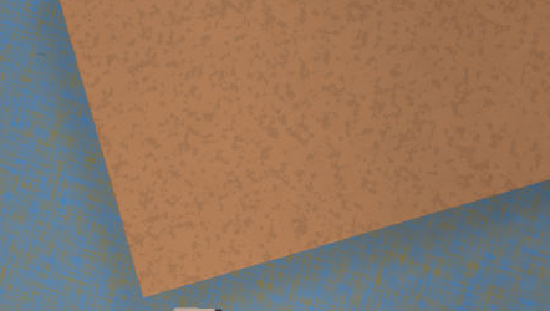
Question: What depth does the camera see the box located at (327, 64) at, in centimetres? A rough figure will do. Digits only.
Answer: 36

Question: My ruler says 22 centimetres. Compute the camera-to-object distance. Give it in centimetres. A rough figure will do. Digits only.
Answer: 22

